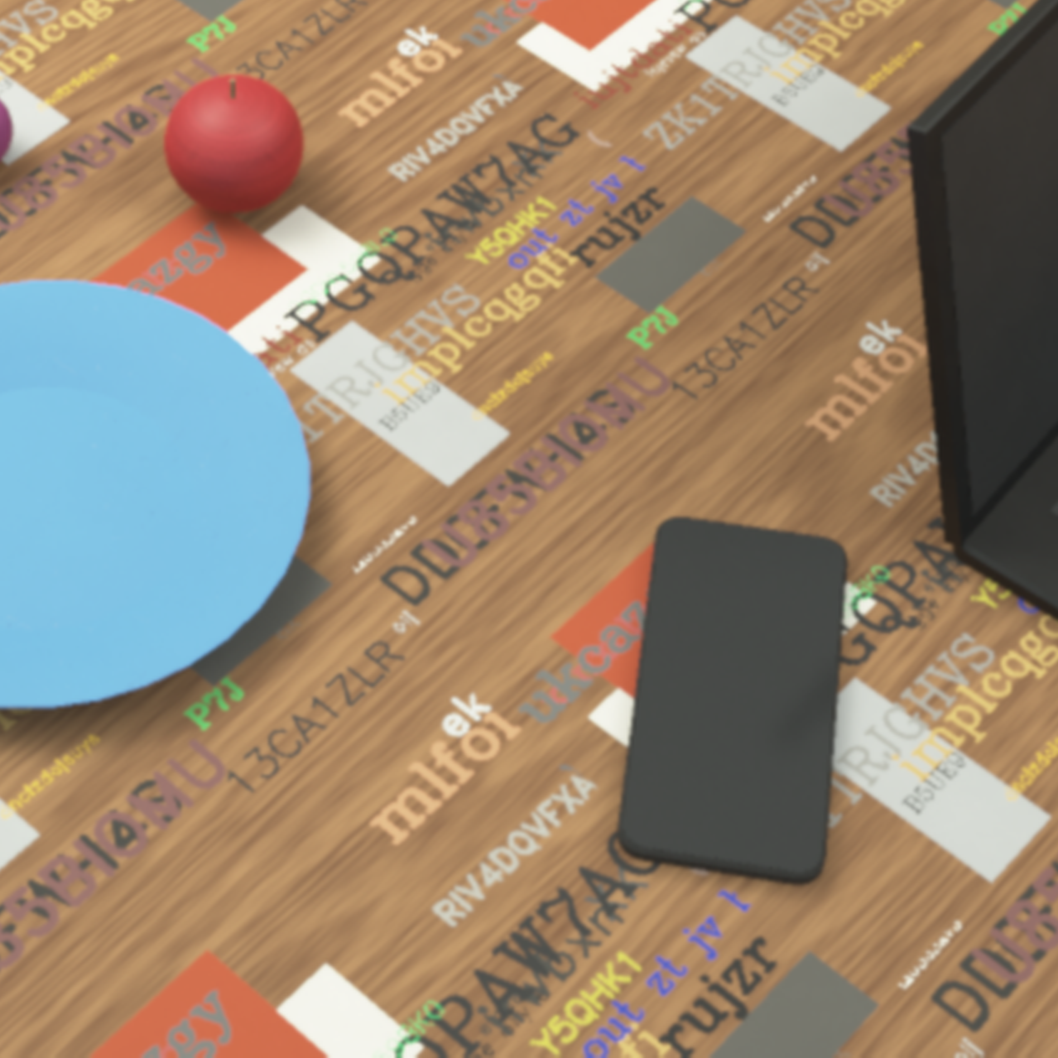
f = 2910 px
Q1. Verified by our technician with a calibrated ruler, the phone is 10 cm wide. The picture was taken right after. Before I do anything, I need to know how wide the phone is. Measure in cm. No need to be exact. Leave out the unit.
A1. 10

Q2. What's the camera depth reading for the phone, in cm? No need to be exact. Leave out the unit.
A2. 148

